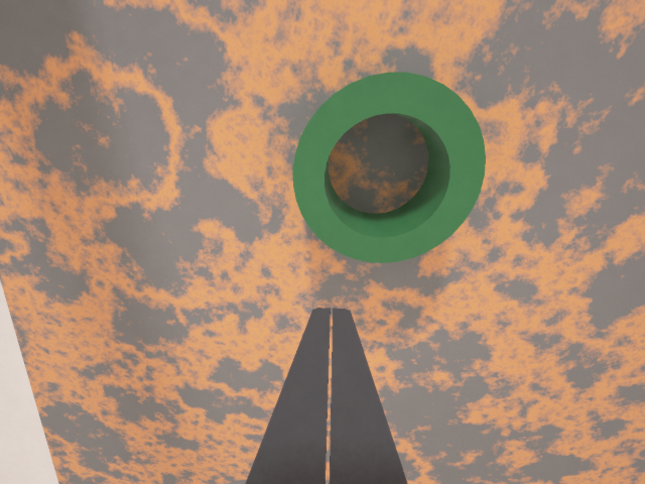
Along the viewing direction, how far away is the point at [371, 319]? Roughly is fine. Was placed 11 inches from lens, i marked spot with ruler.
11 inches
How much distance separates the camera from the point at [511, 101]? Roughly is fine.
about 8 inches
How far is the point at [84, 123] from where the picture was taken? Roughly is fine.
about 9 inches
